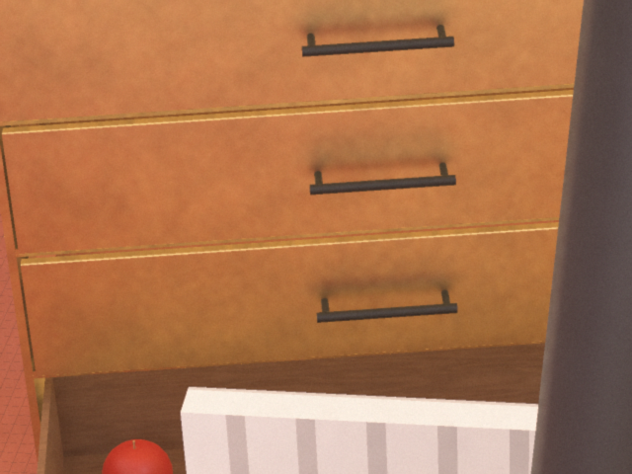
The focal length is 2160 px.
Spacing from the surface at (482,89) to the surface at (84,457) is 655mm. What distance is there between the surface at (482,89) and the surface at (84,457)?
655mm.
